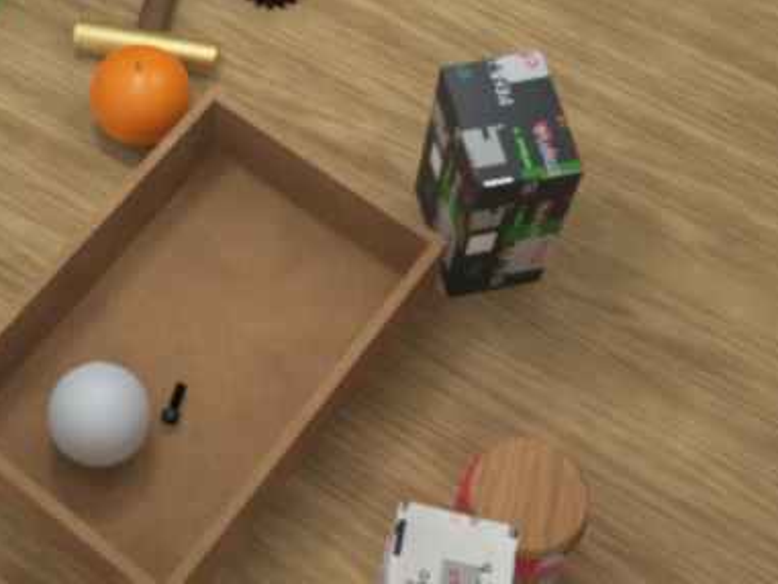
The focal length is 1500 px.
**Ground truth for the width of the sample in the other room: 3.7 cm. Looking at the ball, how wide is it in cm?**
6.4 cm

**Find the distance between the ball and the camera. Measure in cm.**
95.1 cm

